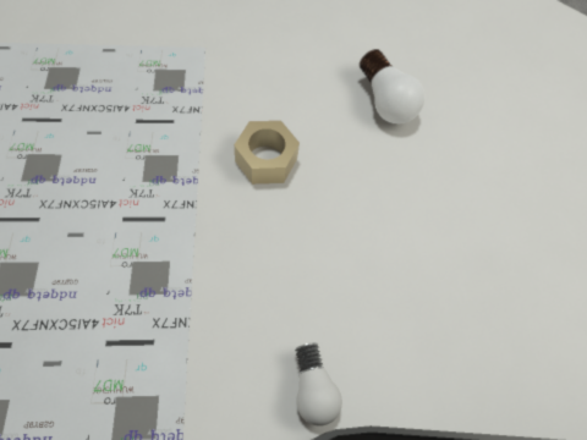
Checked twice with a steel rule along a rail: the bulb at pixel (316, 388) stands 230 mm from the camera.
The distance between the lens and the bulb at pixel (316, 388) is 230 mm.
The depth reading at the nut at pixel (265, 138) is 309 mm.
